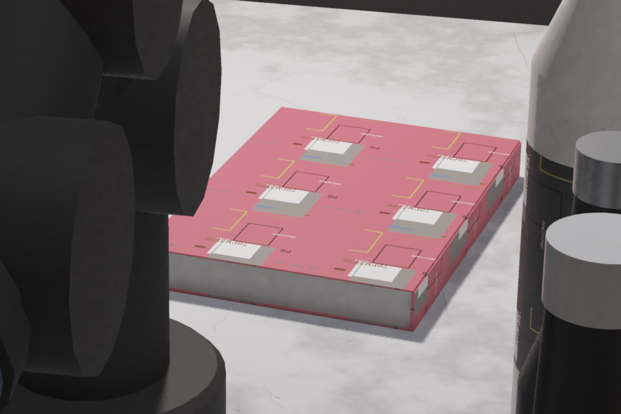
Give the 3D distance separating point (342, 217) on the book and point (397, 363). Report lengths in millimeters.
132
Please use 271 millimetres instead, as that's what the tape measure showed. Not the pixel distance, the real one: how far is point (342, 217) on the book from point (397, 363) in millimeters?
271
